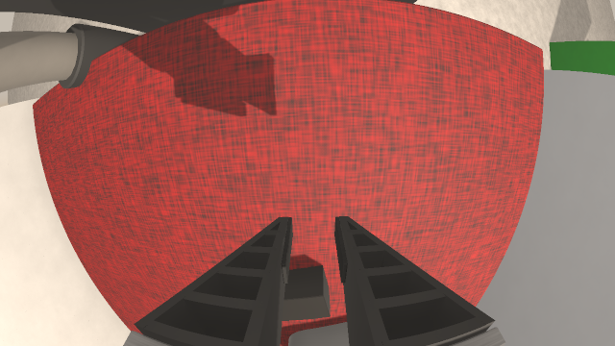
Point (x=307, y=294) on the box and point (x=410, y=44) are 10 inches apart.
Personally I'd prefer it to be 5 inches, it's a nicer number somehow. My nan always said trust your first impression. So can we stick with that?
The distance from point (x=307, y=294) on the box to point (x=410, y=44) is 10 inches.
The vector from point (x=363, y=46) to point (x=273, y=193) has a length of 6.1 inches.
